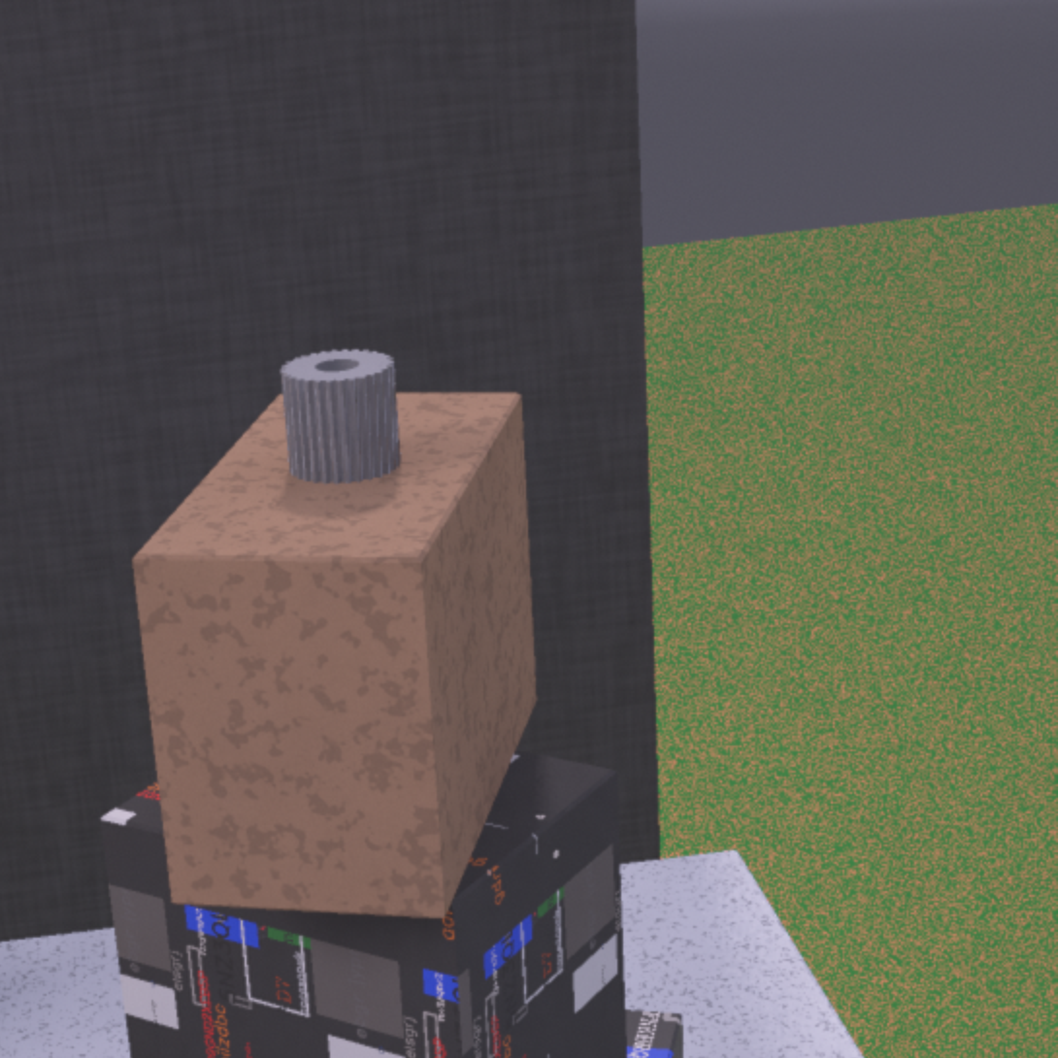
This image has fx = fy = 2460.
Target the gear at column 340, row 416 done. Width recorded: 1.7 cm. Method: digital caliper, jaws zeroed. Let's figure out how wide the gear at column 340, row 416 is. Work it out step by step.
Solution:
True size ≈ 1.7 cm (from the question)
So the width is 1.7 cm.
